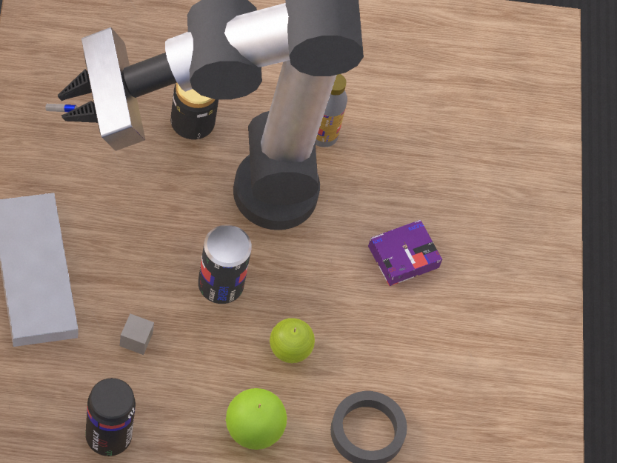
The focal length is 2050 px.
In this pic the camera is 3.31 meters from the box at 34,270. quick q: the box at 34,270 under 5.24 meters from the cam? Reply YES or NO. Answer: YES
